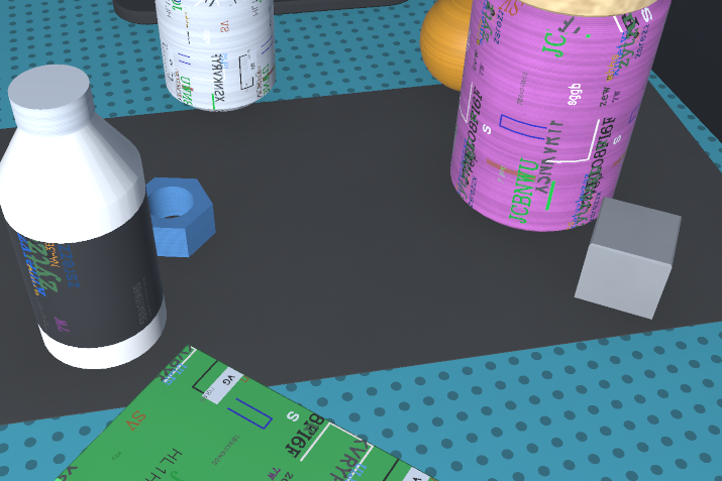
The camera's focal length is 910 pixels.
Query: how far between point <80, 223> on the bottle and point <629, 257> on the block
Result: 0.243 m
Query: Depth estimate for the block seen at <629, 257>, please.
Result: 0.423 m
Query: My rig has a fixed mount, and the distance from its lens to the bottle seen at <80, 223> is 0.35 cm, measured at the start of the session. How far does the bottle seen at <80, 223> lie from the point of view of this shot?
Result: It looks closer to 0.349 m, so I'd double-check that 0.35 cm.
